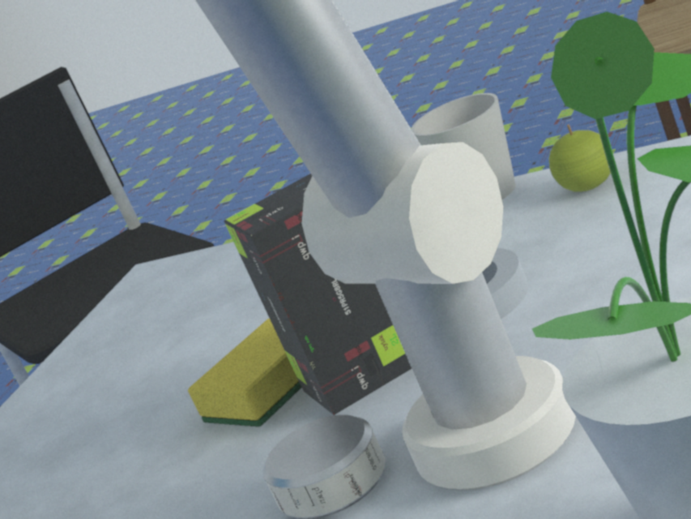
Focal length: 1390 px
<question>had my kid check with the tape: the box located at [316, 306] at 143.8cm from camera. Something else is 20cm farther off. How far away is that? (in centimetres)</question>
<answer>163.8cm.</answer>
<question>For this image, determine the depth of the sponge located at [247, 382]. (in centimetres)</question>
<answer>Around 151.8cm.</answer>
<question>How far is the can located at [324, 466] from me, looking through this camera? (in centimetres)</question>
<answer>Around 128.3cm.</answer>
